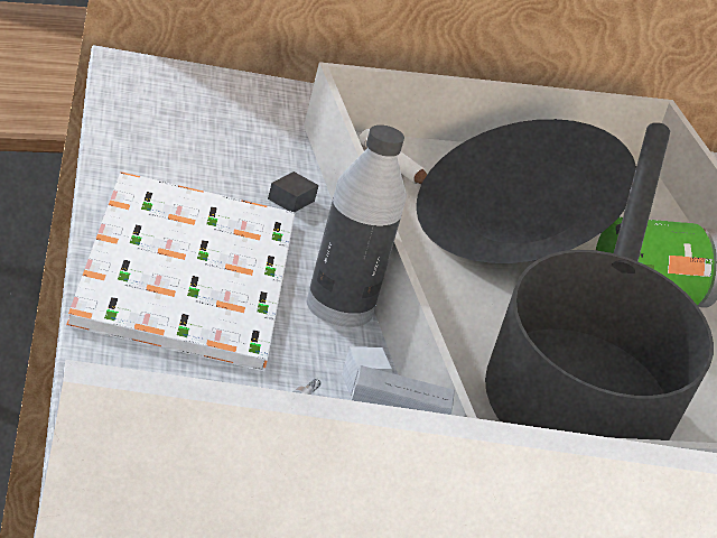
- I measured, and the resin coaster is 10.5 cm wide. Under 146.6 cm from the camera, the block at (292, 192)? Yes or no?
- no
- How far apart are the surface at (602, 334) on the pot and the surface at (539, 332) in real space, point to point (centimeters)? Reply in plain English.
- Roughly 5.7 cm in a straight line.
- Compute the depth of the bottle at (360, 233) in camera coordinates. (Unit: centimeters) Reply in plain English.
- That's 153.9 cm.
